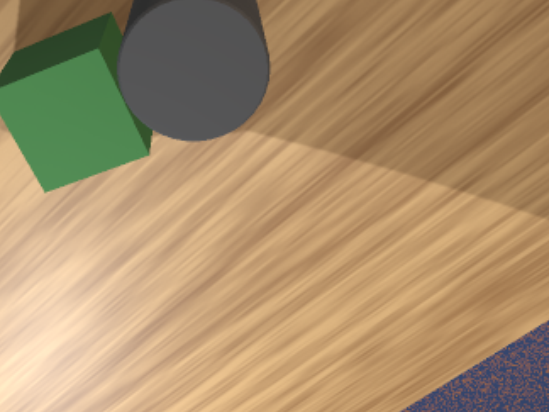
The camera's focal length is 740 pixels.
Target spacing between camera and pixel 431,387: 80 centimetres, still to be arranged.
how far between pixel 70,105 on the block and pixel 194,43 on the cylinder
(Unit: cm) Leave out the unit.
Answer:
5.9
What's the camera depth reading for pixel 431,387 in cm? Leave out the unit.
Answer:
34.2
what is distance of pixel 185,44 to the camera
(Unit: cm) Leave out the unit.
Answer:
18
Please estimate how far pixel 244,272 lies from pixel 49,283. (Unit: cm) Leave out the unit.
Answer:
8.1
